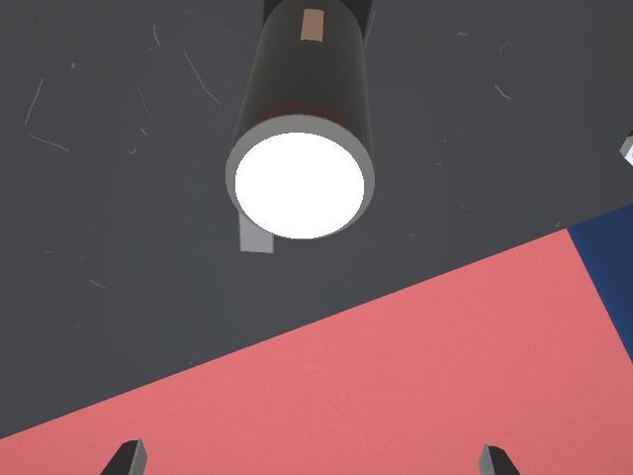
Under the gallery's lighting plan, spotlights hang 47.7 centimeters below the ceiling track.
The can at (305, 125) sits 18.2 centimeters from the camera.
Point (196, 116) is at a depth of 32.8 centimeters.
